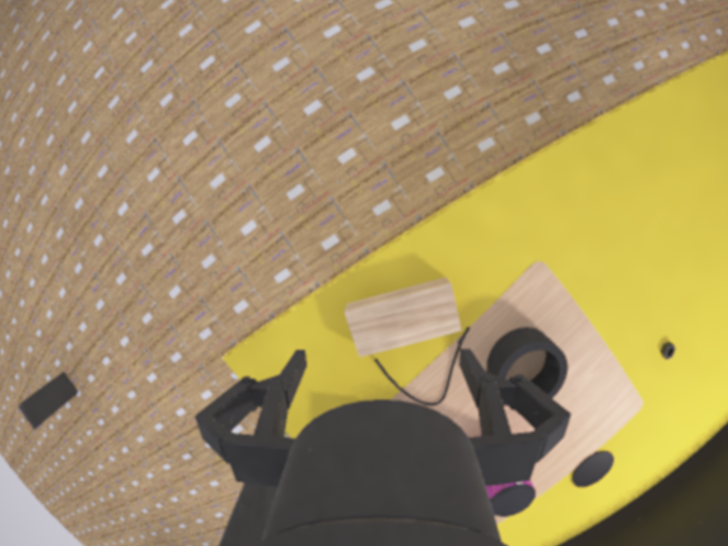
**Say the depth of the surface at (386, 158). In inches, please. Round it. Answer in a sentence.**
Seen from the camera, the surface at (386, 158) lies at a depth of 47 inches.

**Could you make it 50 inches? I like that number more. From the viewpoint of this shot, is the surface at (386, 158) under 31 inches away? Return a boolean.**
False

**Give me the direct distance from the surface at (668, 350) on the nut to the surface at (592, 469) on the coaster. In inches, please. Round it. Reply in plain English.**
Straight-line distance, the surface at (668, 350) on the nut to the surface at (592, 469) on the coaster: 10 inches.

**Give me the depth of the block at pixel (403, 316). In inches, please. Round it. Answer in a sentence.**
Measured from the camera, the block at pixel (403, 316) is 15 inches away.

